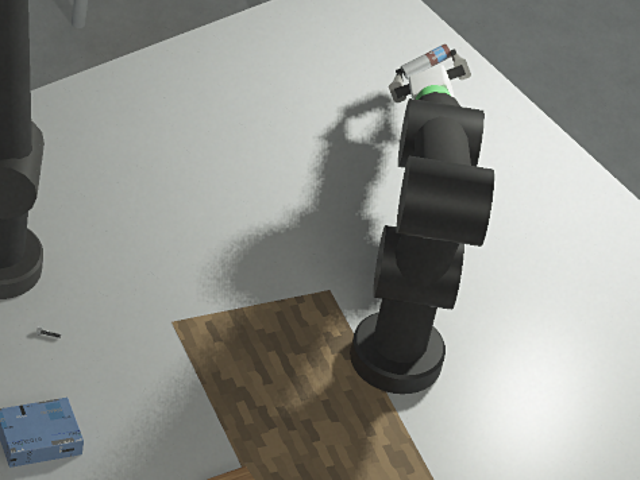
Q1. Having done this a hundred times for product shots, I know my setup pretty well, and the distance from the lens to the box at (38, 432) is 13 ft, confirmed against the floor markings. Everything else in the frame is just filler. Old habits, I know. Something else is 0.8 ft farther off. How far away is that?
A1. 13.8 ft

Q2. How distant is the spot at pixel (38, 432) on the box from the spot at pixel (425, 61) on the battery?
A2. ~3.5 ft

